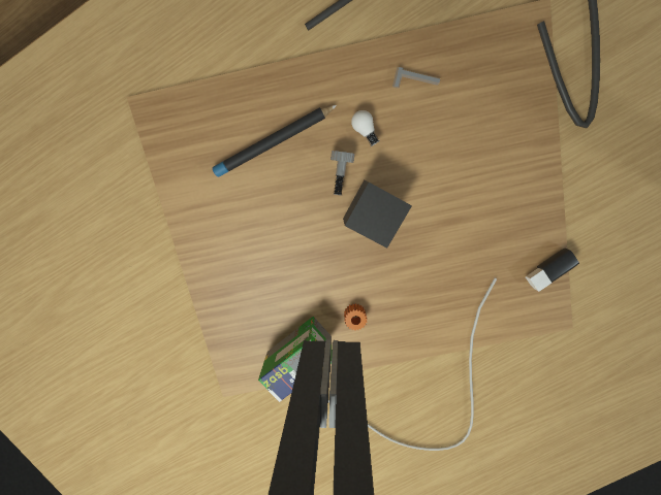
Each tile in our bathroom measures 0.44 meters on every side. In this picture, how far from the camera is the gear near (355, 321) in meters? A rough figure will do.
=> 0.42 meters
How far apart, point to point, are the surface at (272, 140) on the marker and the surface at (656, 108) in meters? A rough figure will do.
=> 0.4 meters
